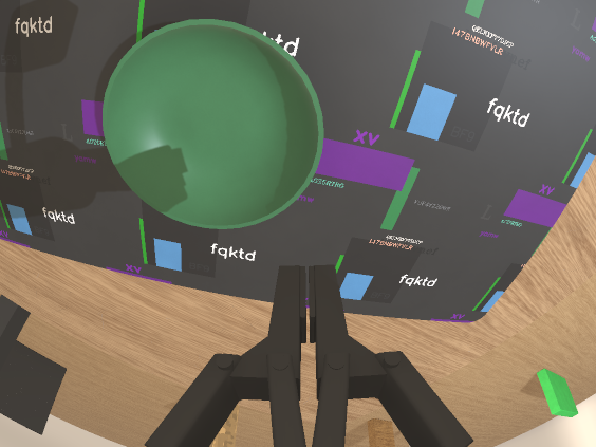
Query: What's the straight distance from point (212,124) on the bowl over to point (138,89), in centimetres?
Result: approx. 5.3 cm
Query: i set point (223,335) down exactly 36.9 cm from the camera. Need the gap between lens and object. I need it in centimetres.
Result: 36.9 cm
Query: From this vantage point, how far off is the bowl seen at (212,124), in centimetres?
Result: approx. 20.9 cm
